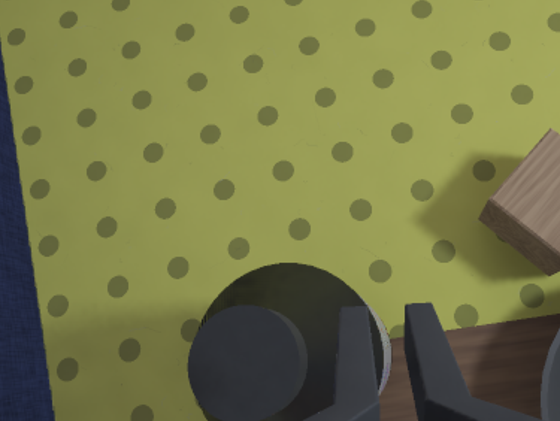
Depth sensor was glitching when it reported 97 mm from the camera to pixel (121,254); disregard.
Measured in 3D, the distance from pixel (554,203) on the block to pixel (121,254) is 248 mm.
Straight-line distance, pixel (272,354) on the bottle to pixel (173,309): 207 mm.
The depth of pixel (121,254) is 369 mm.
